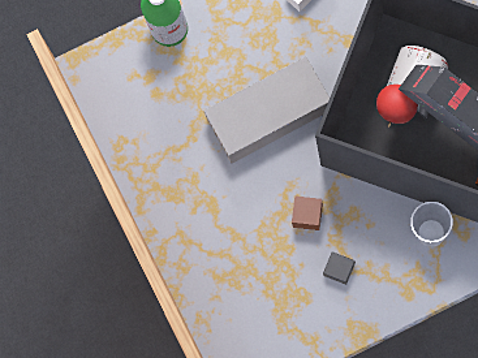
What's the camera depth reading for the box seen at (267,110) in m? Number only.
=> 3.67
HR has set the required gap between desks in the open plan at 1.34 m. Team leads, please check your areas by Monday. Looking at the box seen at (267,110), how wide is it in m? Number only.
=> 0.1
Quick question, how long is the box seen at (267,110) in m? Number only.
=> 0.2
